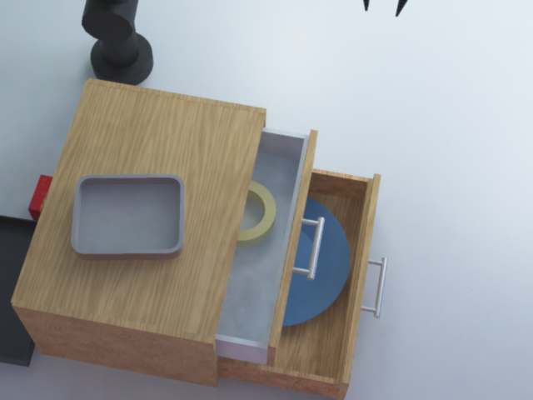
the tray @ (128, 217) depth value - 1.39 m
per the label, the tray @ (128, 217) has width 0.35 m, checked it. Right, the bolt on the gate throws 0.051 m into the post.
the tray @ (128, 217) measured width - 0.35 m
